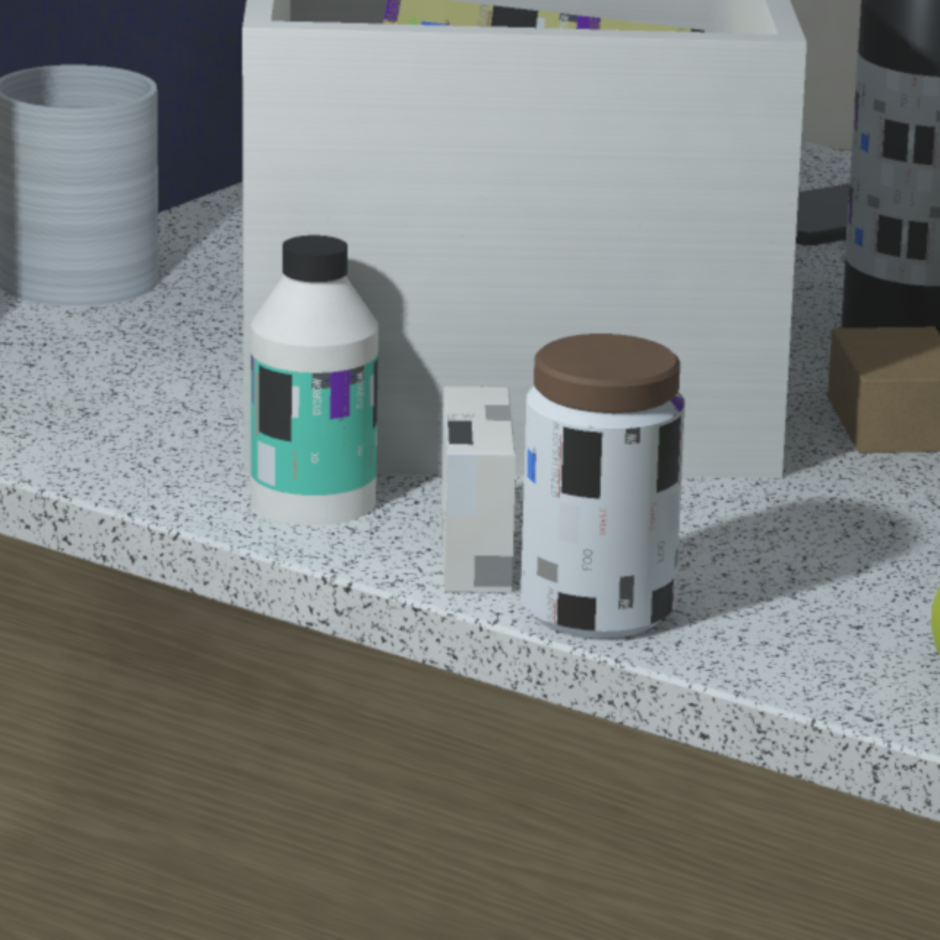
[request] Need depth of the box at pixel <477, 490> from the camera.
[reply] Roughly 1.61 m.
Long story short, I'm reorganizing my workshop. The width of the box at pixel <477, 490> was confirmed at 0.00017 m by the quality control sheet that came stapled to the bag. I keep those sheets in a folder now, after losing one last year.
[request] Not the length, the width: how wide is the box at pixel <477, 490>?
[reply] Roughly 0.03 m. The 0.00017 m figure must have the wrong number or unit.
